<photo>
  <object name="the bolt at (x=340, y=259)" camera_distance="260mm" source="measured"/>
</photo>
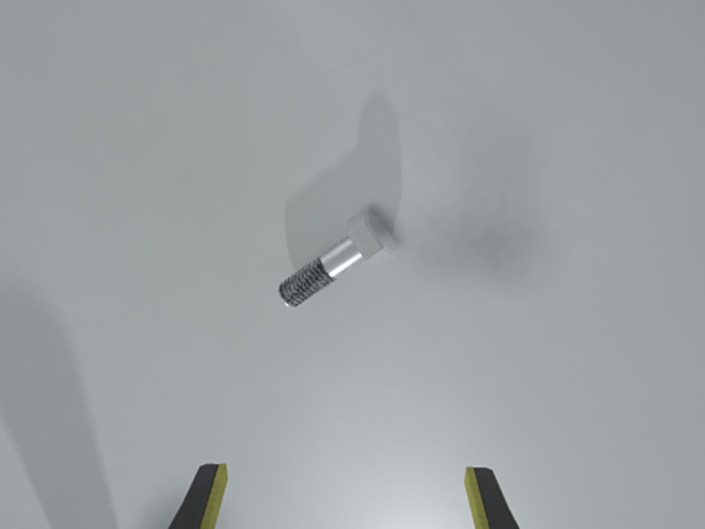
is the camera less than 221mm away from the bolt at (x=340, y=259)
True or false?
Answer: False.
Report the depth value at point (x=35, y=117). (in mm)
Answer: 310
